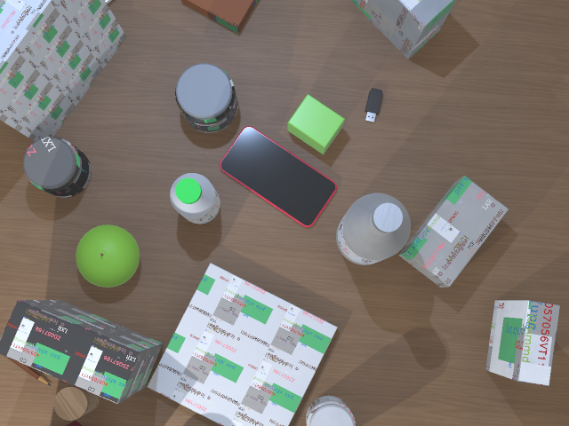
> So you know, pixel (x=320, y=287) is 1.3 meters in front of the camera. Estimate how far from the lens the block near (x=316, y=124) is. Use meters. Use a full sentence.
Measured from the camera, the block near (x=316, y=124) is 1.256 meters away.
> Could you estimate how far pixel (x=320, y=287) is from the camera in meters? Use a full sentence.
The depth at pixel (x=320, y=287) is 1.3 meters.
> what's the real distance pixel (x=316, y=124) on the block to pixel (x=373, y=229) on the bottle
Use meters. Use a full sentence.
The Euclidean distance from pixel (x=316, y=124) on the block to pixel (x=373, y=229) on the bottle measures 0.26 meters.
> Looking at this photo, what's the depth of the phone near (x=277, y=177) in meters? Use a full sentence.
The phone near (x=277, y=177) has a depth from the camera of 1.305 meters.
